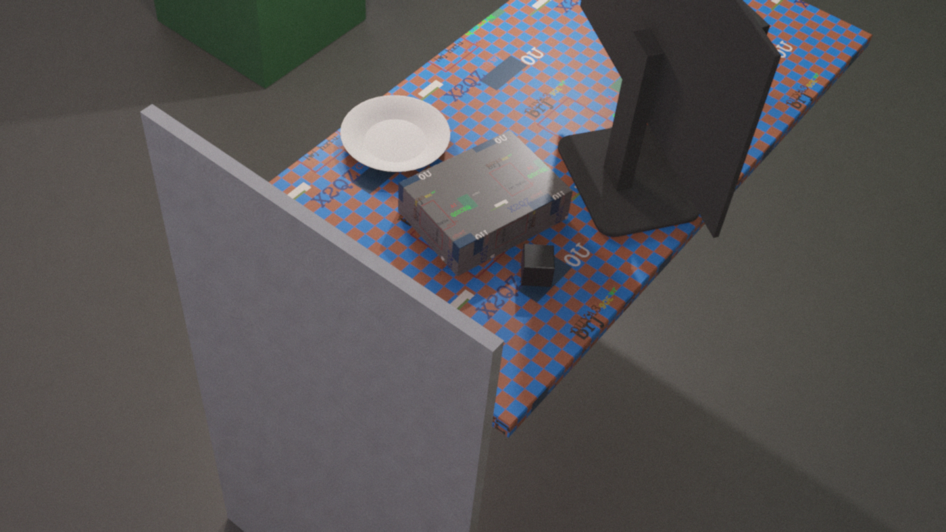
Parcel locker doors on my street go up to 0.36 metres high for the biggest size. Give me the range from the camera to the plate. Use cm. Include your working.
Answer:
Physical size ≈ 17.3 cm
Edge pixels: (340, 133), (449, 133)
Size in pixels = 449 - 340 = 109 px
Focal length ≈ 1150 px
Distance from the camera = focal length × physical size / size in pixels = 1150 × 17.3 / 109 = 182.5 cm
